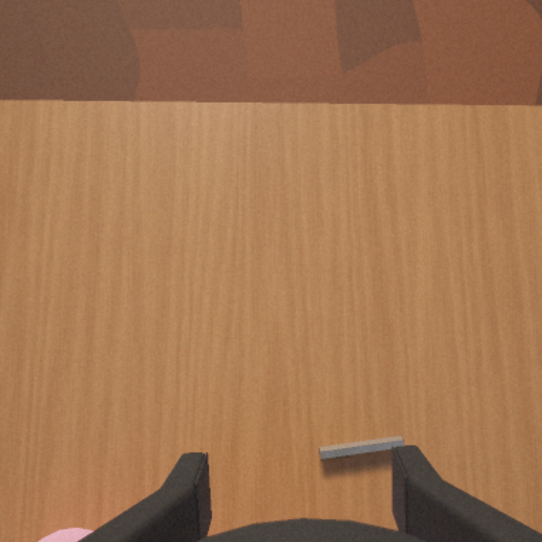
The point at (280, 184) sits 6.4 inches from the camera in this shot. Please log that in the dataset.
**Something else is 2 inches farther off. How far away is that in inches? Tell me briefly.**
Going by the figure you gave, it's 8.4 inches.

